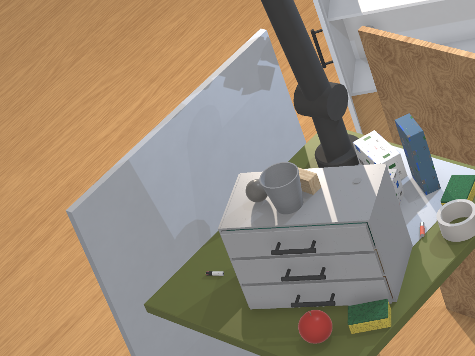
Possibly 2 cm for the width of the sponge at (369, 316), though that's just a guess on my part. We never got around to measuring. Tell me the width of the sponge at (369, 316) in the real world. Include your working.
Distance from the camera ≈ 484.5 cm
Edges: (366, 303), (372, 330)
Apparent size = √((372 − 366)² + (330 − 303)²) = 28 px
Focal length ≈ 2170 px
Physical size = distance from the camera × apparent size / focal length = 484.5 × 28 / 2170 = 6.3 cm
